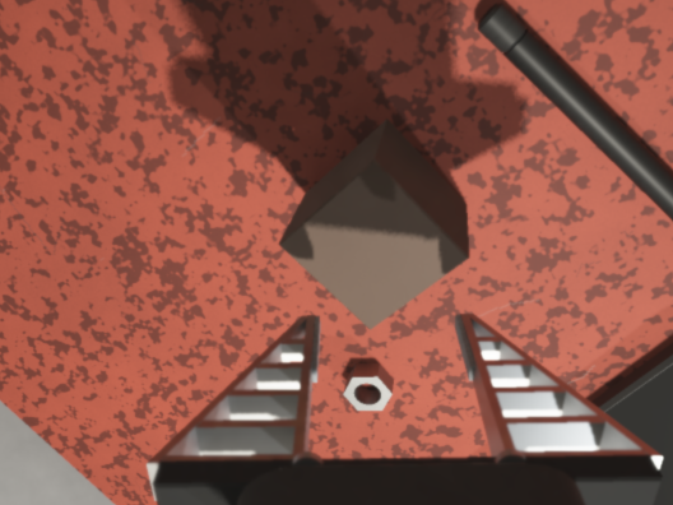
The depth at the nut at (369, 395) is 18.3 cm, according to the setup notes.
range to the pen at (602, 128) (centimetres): 13.3
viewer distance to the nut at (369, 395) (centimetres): 18.3
